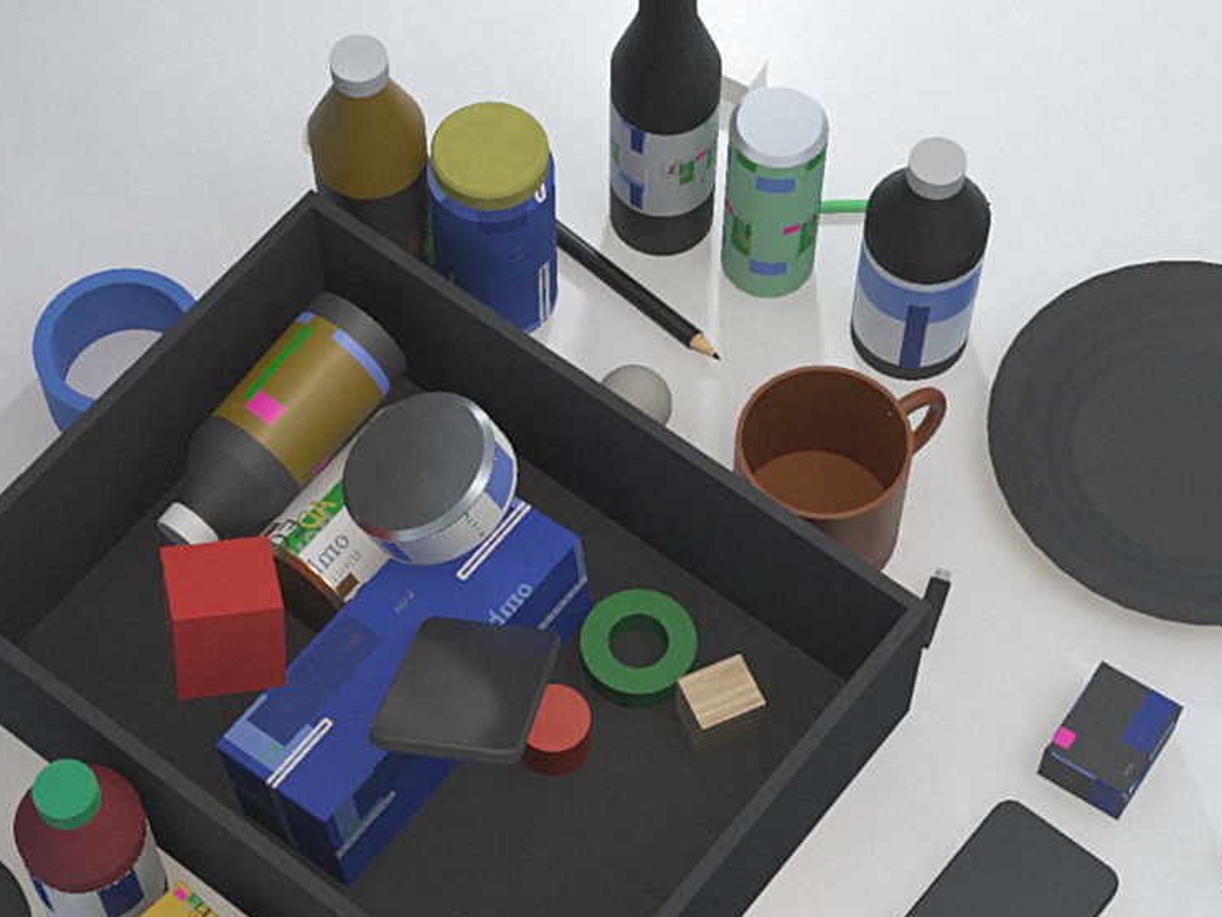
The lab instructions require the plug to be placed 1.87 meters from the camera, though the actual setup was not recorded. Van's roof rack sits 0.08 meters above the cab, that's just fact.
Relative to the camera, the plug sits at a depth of 1.55 meters.
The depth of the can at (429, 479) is 1.45 meters.
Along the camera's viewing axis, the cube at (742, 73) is 1.7 meters out.
